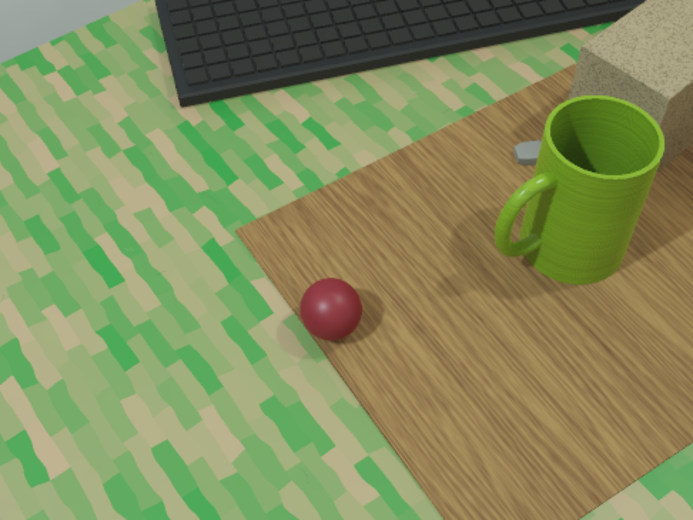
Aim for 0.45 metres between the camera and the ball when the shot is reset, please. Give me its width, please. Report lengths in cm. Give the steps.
Depth ~ 60.0 cm
Opposite edges: (300, 309), (361, 309)
Span in the image = 361 - 300 = 61 px
Focal length ~ 960 px
Physical span = depth * span in the image / focal length = 60.0 * 61 / 960 = 3.8 cm
